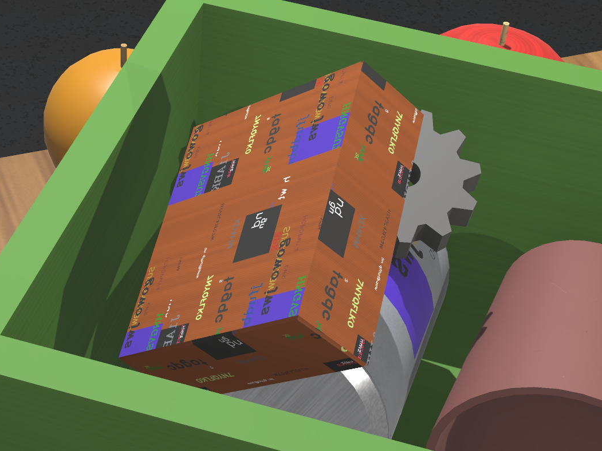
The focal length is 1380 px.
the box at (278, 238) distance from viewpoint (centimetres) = 36.9
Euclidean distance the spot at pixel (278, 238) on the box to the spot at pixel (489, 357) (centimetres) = 10.7
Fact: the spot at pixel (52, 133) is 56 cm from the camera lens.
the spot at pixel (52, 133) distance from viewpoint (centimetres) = 56
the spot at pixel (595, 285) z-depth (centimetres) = 46.4
